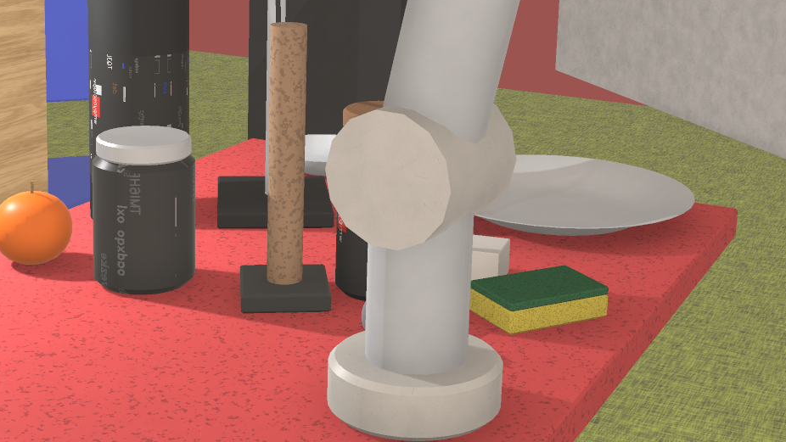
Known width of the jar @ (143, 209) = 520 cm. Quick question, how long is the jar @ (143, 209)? 13.1 cm
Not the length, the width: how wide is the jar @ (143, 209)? That 520 cm doesn't fit this picture. I'd estimate 7.6 cm.
